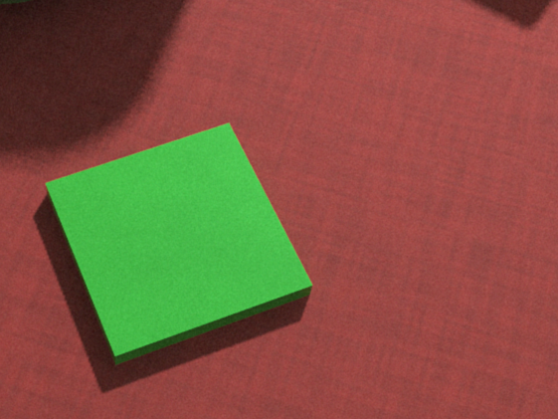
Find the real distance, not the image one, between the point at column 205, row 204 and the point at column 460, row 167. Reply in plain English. As the crow flies, the point at column 205, row 204 to the point at column 460, row 167 is 8.9 cm.
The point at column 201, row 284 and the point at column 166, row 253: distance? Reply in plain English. Straight-line distance, the point at column 201, row 284 to the point at column 166, row 253: 1.5 cm.
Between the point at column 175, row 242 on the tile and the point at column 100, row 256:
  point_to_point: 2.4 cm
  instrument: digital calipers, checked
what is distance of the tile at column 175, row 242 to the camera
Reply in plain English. The depth of the tile at column 175, row 242 is 36.9 cm.
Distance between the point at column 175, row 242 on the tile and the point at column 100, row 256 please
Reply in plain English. The segment joining the point at column 175, row 242 on the tile and the point at column 100, row 256 has a length of 2.4 cm.
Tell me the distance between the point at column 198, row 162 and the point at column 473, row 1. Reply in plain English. The Euclidean distance from the point at column 198, row 162 to the point at column 473, row 1 measures 12.7 cm.
